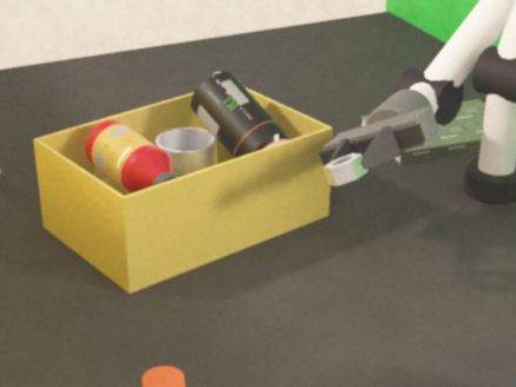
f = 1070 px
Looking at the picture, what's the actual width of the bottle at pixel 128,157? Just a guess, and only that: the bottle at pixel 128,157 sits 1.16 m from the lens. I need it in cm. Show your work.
Distance ≈ 124.5 cm
Endpoints: (114, 179), (145, 139)
Size in the image = √((145 − 114)² + (179 − 139)²) = 51 px
Real size = distance × size in the image / focal length = 124.5 × 51 / 1070 = 5.9 cm
